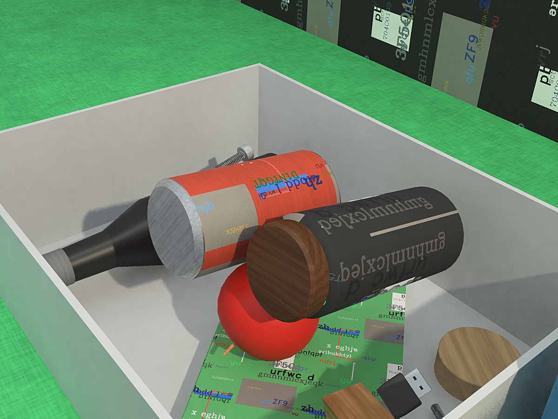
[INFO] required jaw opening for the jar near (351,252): 2.4in
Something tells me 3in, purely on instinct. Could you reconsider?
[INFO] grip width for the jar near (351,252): 2.4in
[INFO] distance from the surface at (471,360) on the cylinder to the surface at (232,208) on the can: 7.9in
